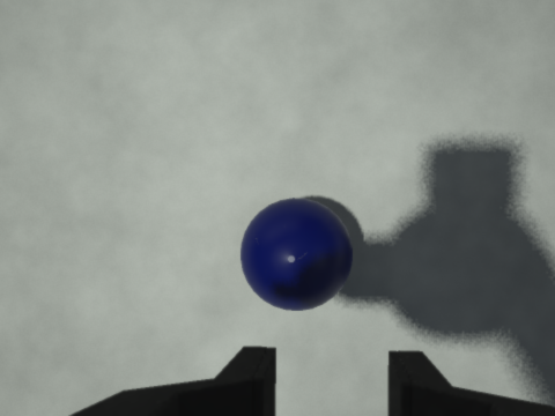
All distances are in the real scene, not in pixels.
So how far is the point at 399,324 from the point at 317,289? 0.086 m
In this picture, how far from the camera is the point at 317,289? 0.213 m
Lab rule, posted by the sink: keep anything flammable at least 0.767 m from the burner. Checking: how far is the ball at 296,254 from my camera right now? 0.207 m
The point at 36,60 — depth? 0.302 m
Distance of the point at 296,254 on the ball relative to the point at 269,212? 0.031 m
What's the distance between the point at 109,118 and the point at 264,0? 0.136 m
